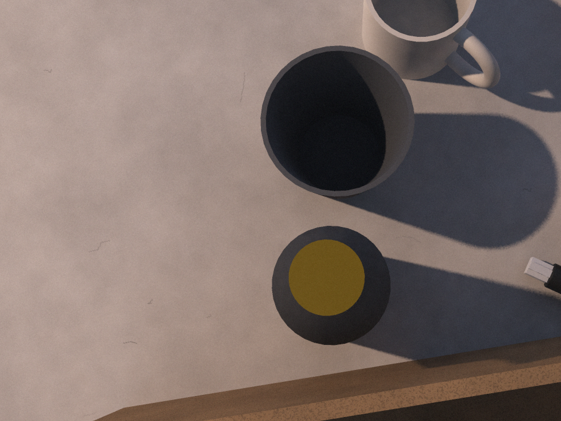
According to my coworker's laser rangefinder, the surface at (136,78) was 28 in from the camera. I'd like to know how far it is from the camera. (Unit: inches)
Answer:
28 in.
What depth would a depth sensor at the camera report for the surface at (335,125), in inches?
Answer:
27.1 in.
